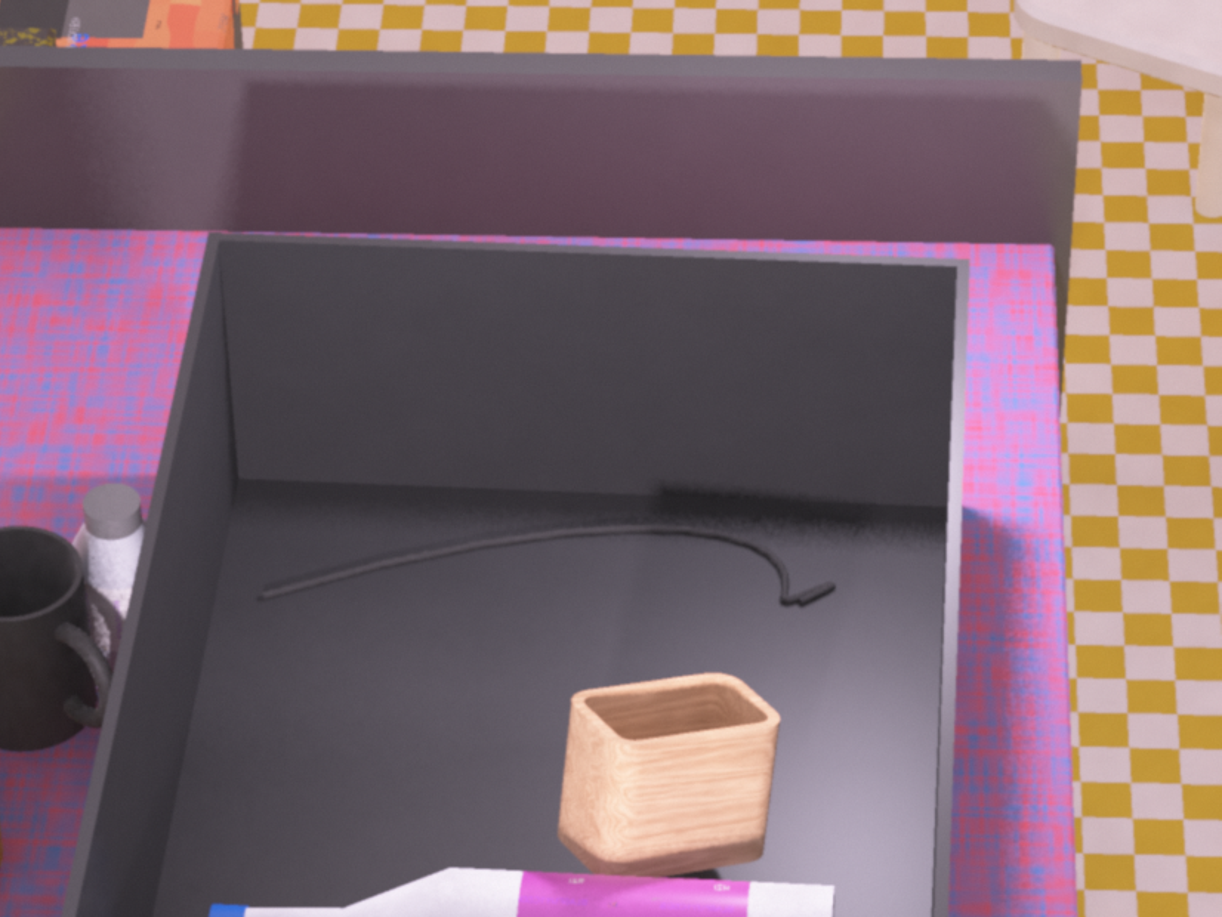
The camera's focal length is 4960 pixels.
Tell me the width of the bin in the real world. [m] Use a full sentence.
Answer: For the bin, the width is 0.1 m.
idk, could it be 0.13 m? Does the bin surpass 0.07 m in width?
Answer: Yes
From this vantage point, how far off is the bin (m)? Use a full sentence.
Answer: In camera coordinates, the bin has a depth of 2.4 m.
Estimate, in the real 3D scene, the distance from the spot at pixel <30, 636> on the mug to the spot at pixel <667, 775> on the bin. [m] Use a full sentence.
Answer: The direct distance between the spot at pixel <30, 636> on the mug and the spot at pixel <667, 775> on the bin works out to 0.35 m.
